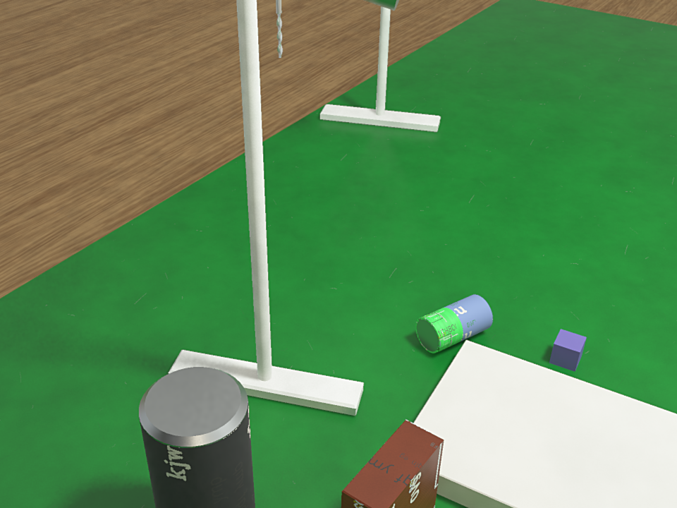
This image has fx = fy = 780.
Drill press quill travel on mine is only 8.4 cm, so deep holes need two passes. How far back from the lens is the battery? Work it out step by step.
Physical size ≈ 6.8 cm
Endpoints: (419, 339), (489, 306)
Apparent size = √((489 − 419)² + (339 − 306)²) = 77 px
Distance from the camera = focal length × physical size ÷ apparent size = 780 × 6.8 ÷ 77 = 68.9 cm
